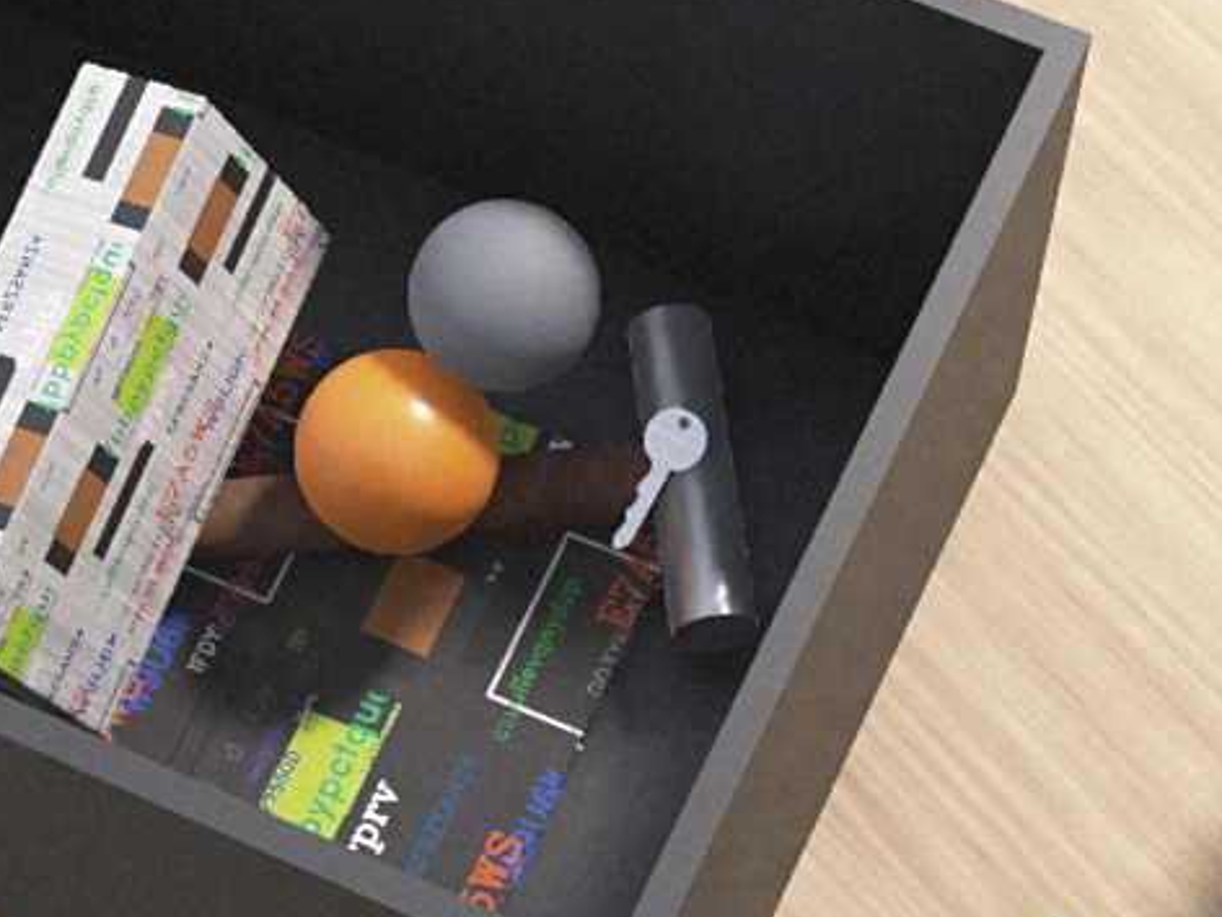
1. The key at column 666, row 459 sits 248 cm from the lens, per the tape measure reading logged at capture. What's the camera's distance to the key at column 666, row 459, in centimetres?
The depth is 248 centimeters.
